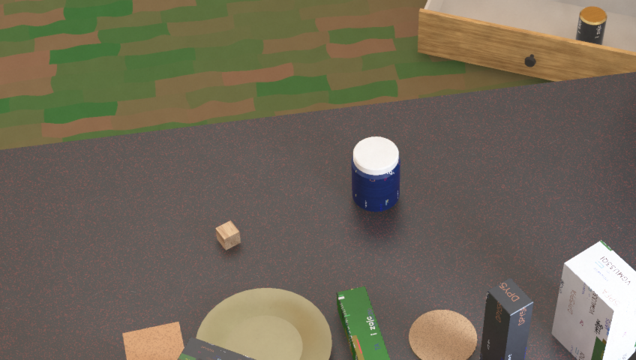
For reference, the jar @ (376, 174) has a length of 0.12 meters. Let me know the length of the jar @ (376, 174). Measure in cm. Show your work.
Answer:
Real size ≈ 12.0 cm (your figure)
There's nothing to calculate: the length is 12.0 cm.
